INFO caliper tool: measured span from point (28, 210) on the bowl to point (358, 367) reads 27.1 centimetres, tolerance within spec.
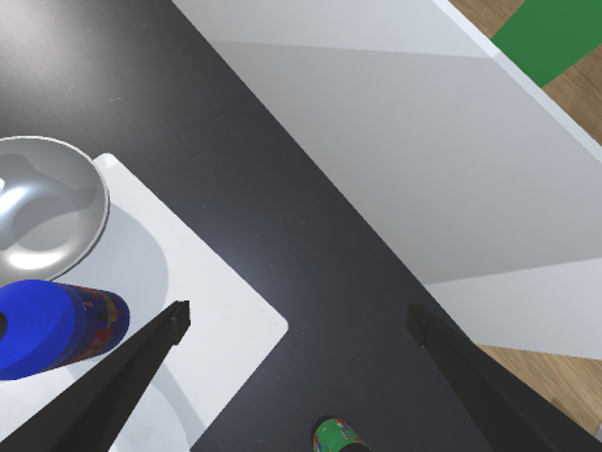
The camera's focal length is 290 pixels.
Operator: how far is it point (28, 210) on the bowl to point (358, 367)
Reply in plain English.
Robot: The vector from point (28, 210) on the bowl to point (358, 367) has a length of 27.1 centimetres.
